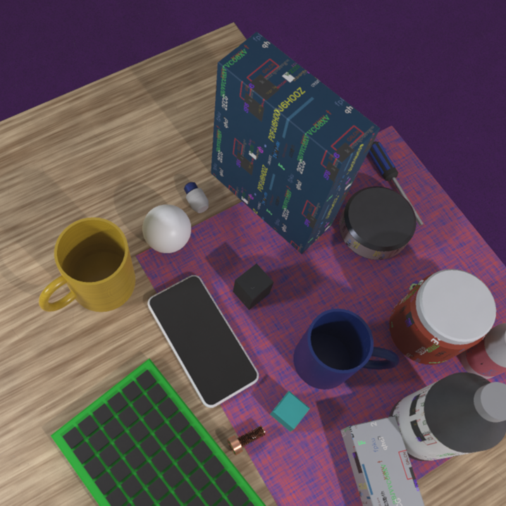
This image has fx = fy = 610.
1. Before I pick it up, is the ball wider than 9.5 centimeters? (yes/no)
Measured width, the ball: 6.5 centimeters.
no
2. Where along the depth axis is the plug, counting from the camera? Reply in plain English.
Seen from the camera, the plug lies at a depth of 87.6 centimeters.
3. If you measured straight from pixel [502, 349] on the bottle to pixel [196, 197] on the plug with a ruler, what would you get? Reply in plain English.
Measured point to point, pixel [502, 349] on the bottle and pixel [196, 197] on the plug are 44.1 centimeters apart.
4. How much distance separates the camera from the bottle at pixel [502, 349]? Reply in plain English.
The depth of the bottle at pixel [502, 349] is 72.5 centimeters.
